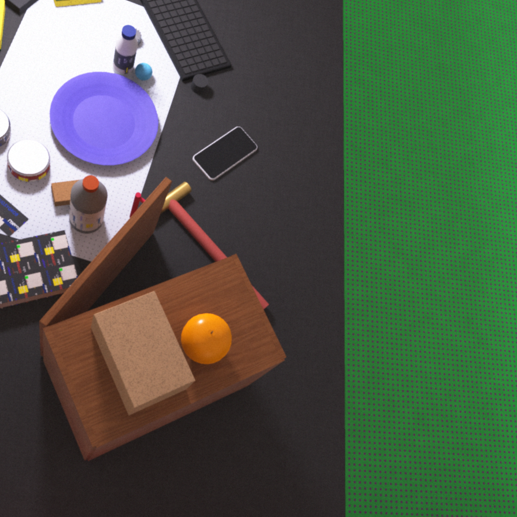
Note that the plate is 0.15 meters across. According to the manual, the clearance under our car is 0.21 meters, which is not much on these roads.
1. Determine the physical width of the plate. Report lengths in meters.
0.15 meters
